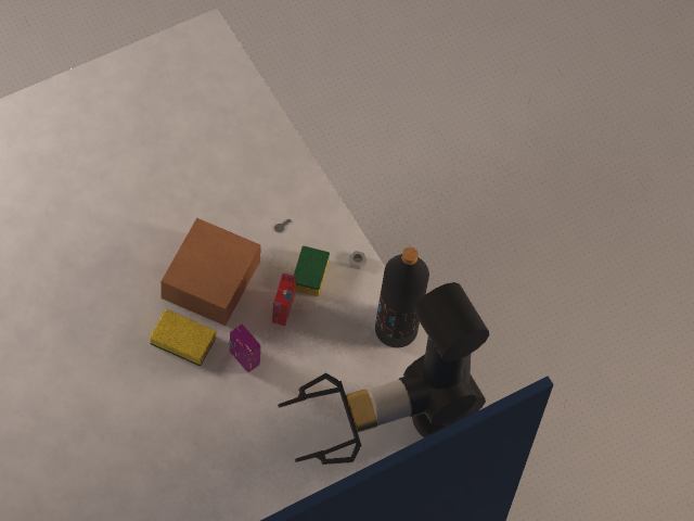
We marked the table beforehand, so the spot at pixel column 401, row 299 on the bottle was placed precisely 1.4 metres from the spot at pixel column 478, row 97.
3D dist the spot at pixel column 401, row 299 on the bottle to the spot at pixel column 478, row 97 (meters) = 1.4
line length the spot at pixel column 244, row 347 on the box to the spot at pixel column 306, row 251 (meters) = 0.3
